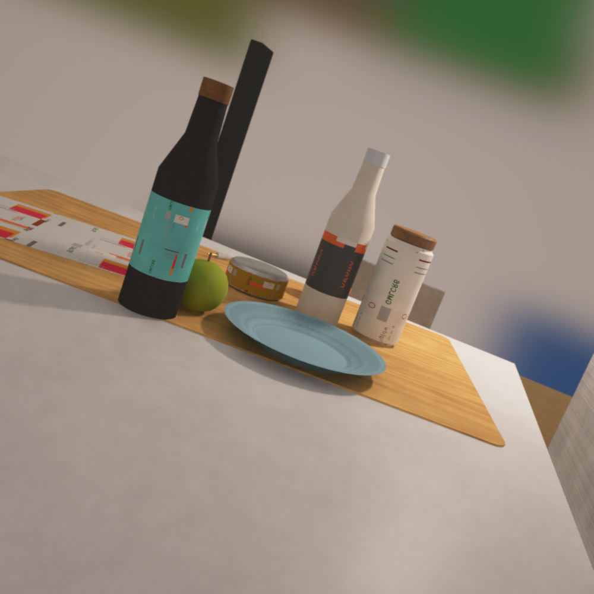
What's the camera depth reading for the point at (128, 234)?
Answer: about 93.9 cm
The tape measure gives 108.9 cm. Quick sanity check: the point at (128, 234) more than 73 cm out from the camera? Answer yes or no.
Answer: yes
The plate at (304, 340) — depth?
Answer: about 84 cm
